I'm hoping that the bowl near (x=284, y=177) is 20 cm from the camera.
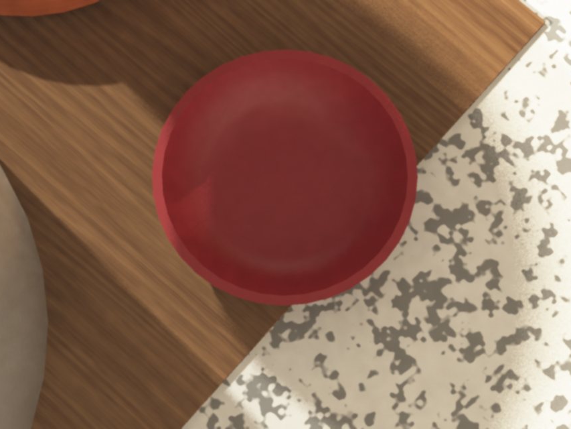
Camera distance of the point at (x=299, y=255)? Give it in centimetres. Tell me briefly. 50.3 cm or so.
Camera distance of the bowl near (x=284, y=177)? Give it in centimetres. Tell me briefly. Depth: 50.9 cm.
